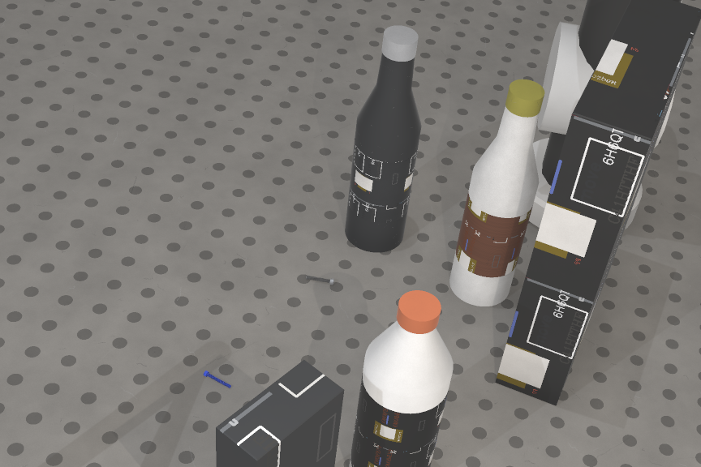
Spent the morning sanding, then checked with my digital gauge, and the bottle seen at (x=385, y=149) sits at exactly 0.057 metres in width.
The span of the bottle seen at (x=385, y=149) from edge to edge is 0.057 metres.
